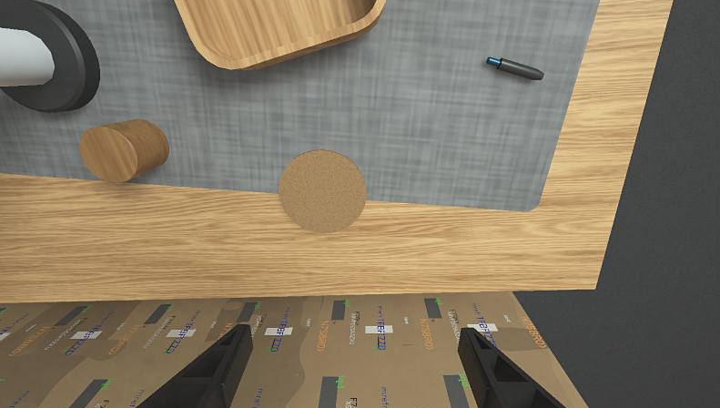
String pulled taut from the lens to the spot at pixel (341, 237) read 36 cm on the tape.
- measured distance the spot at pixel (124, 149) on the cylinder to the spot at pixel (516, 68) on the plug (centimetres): 34.1
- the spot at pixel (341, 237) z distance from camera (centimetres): 36
